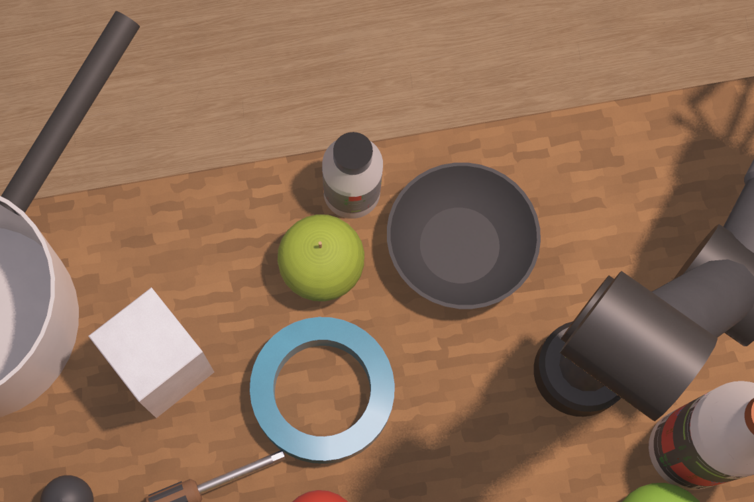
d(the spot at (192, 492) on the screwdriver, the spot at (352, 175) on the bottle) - 0.271 metres
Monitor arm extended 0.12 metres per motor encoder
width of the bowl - 0.121 metres
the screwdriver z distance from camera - 0.903 metres
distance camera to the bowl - 0.966 metres
